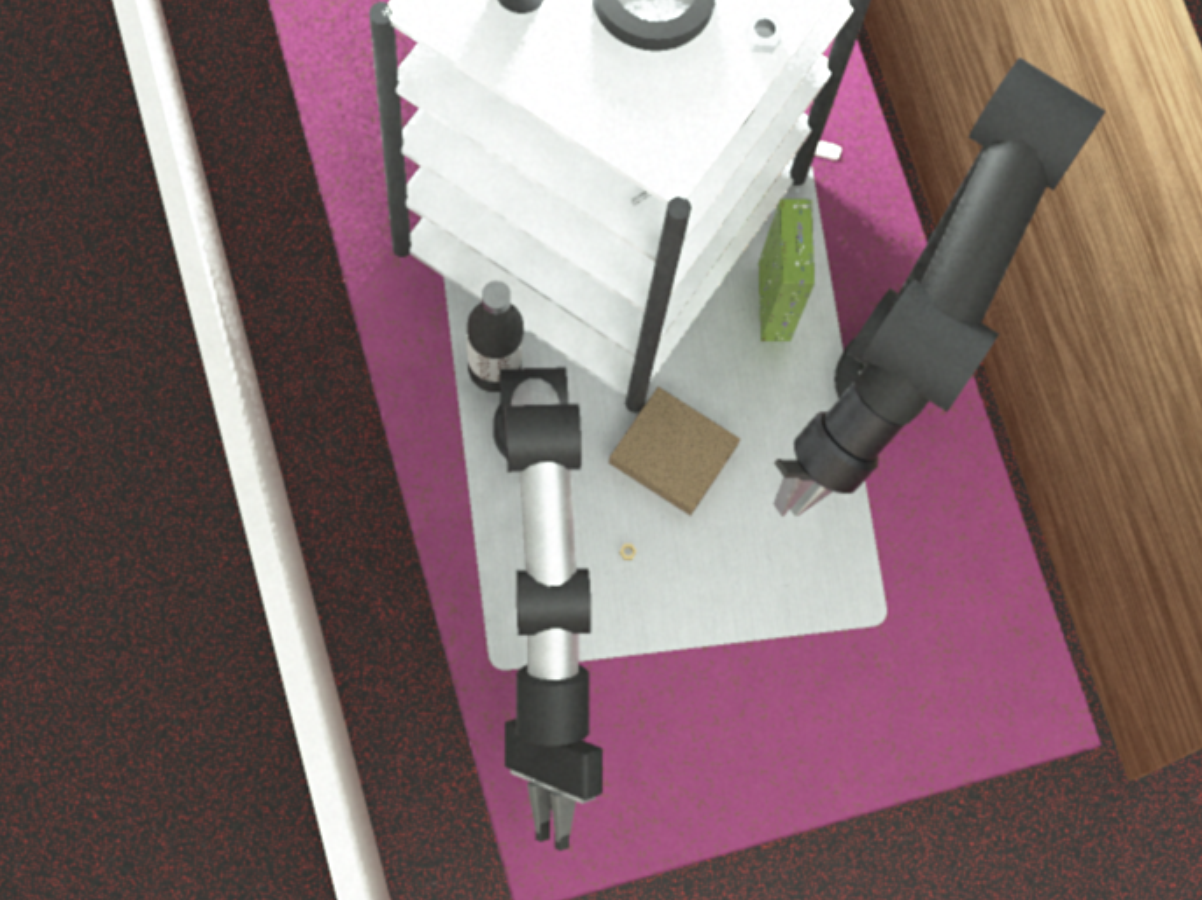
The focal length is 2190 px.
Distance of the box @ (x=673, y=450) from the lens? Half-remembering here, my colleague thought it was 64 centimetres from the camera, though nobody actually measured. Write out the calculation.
Actual size ≈ 10.8 cm
Edges: (633, 423), (715, 478)
Size in pixels = sqrt((715 - 633)^2 + (478 - 423)^2) = 99 px
Depth = focal length * actual size / size in pixels = 2190 * 10.8 / 99 = 238.9 cm
